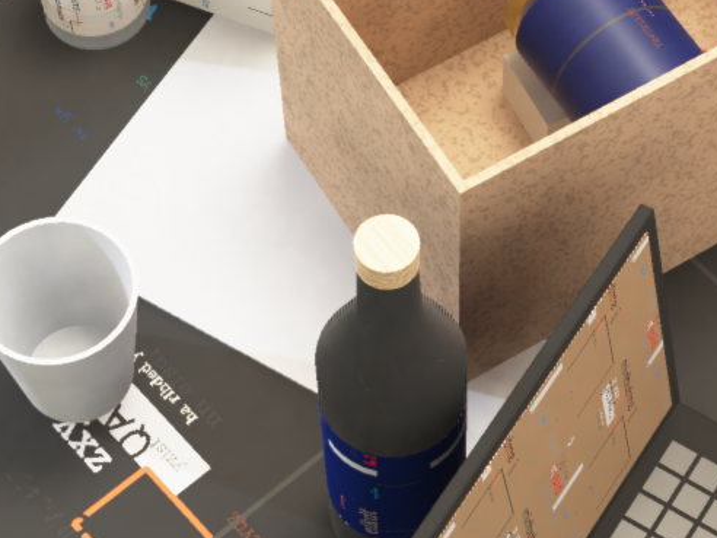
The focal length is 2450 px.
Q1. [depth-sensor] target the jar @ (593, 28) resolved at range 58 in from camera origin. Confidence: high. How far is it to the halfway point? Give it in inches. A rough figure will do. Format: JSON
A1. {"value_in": 29}

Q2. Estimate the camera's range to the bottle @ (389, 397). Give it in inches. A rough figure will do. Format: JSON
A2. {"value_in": 50}

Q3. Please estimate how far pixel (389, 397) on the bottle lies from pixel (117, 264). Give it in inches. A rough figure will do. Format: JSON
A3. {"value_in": 10}

